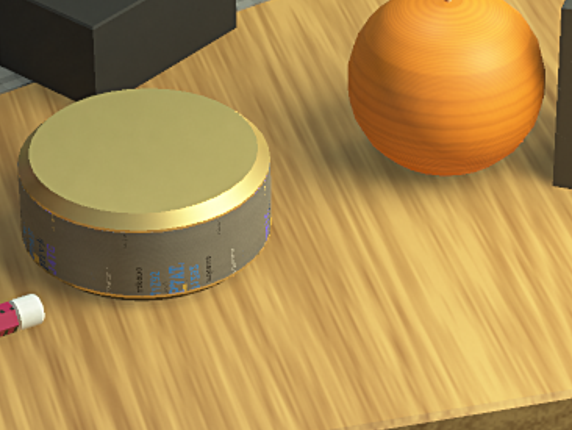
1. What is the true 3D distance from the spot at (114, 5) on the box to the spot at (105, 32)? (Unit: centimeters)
I get 1.2 centimetres.
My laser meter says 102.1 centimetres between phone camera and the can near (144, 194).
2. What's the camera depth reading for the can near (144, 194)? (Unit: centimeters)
It's 102.1 centimetres, as stated.
